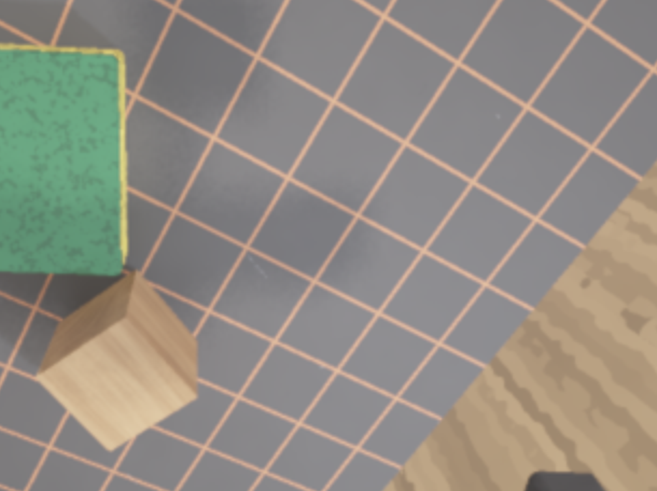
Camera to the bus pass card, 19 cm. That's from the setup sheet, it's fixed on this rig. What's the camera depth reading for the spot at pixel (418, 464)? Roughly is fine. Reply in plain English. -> Seen from the camera, the spot at pixel (418, 464) lies at a depth of 79 cm.
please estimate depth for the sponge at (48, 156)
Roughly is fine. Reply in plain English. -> Seen from the camera, the sponge at (48, 156) lies at a depth of 25 cm.
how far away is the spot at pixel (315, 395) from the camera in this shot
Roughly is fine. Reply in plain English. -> The range from the camera to the spot at pixel (315, 395) is 35 cm.
